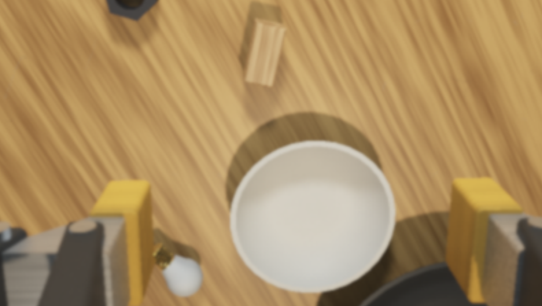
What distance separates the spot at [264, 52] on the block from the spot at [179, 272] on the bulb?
Looks like 14.1 centimetres.
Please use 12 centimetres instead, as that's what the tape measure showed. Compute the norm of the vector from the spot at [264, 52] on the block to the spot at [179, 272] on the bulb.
12 centimetres
